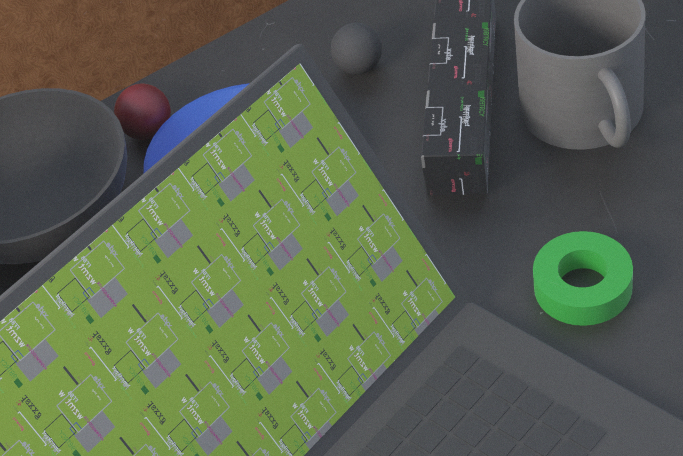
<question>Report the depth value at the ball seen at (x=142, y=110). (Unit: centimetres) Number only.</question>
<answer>104.5</answer>
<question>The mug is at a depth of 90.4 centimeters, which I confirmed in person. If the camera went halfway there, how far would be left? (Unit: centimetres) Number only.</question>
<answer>45.2</answer>
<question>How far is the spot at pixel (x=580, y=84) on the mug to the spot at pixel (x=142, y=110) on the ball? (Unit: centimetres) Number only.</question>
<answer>30.8</answer>
